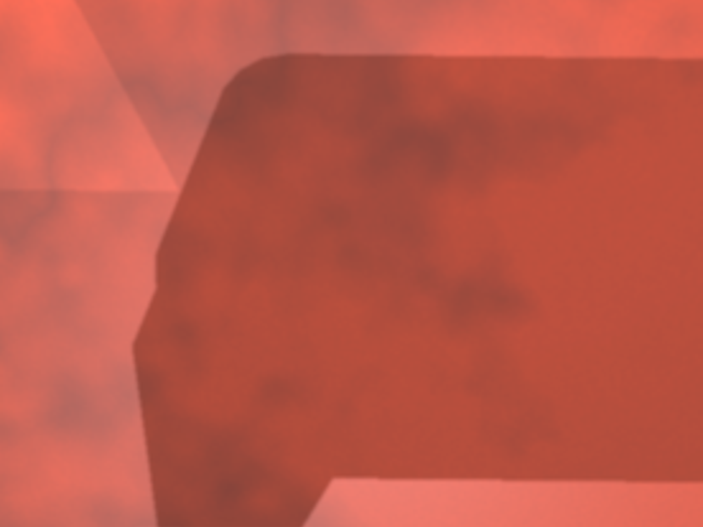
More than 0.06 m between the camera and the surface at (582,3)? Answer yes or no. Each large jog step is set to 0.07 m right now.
yes
